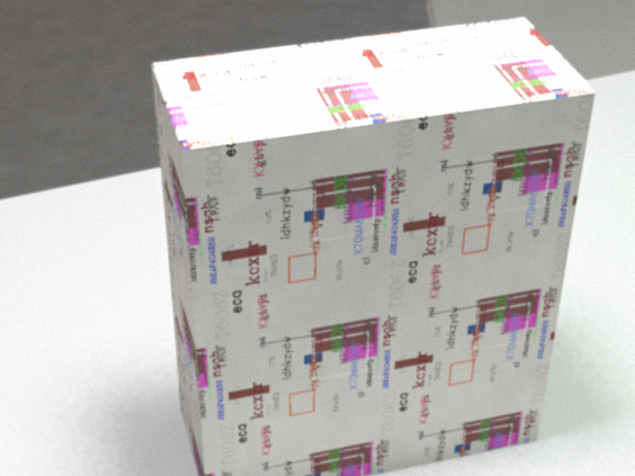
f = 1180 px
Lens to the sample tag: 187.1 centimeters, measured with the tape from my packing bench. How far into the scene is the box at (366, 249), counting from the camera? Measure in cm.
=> 45.4 centimeters
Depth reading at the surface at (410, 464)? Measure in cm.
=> 53.4 centimeters
